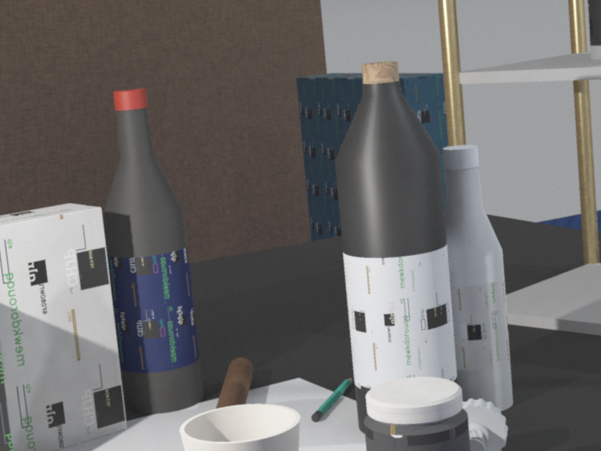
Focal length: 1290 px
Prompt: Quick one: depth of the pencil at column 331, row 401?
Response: 118.3 cm

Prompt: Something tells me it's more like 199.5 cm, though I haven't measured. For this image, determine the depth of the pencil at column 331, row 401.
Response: 118.3 cm

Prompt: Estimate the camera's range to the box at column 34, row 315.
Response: 111.2 cm

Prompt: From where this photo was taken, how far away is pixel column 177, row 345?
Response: 121.2 cm

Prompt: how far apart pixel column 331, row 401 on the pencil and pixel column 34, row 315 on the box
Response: 27.9 cm

